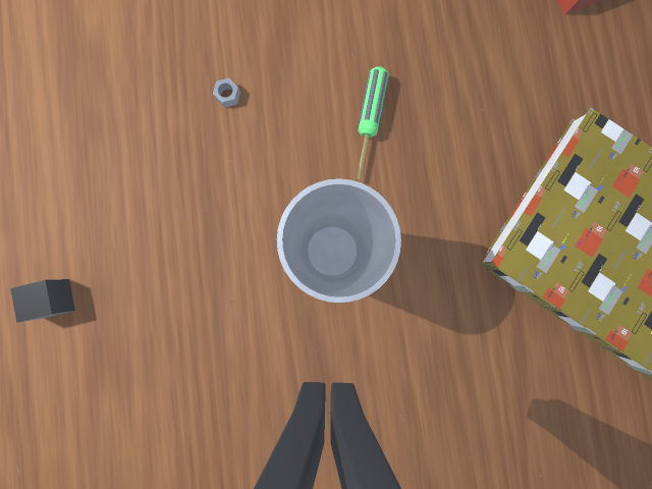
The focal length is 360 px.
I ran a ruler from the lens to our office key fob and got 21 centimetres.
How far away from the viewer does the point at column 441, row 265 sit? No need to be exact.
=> 31 centimetres
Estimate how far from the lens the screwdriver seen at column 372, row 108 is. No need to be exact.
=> 30 centimetres
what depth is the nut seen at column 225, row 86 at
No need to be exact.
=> 32 centimetres
